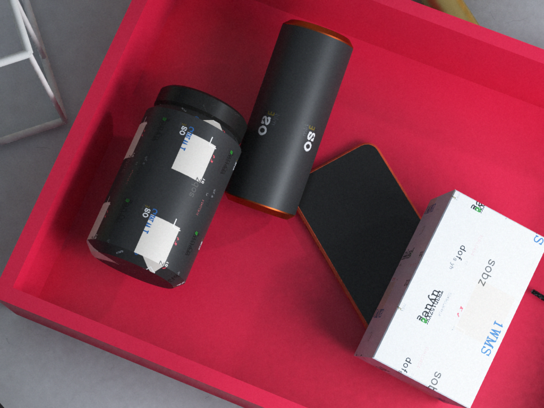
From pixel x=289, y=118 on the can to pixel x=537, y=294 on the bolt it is 8.6 in.
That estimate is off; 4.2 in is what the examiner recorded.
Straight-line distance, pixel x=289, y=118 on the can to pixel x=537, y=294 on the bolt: 4.2 in.
